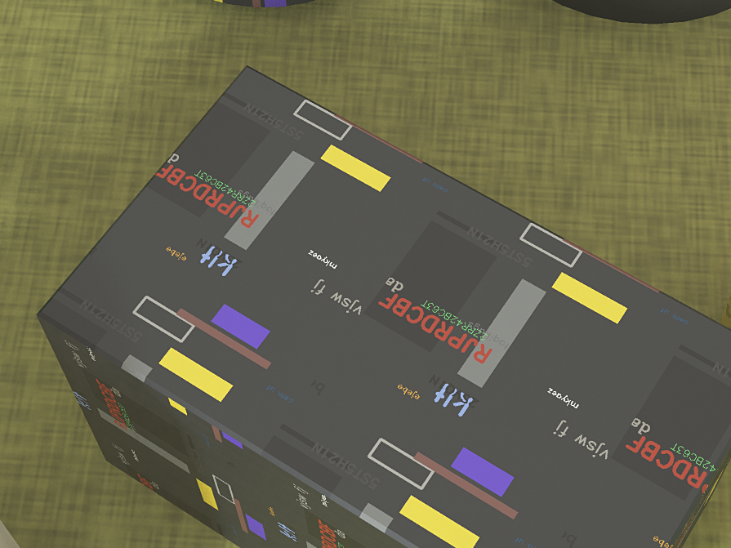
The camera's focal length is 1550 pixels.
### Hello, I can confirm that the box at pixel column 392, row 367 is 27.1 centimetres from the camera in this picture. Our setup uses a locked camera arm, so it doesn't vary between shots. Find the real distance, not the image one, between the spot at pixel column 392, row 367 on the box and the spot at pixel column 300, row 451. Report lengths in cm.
2.2 centimetres.

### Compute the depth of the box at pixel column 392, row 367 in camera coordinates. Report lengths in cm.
27.1 centimetres.

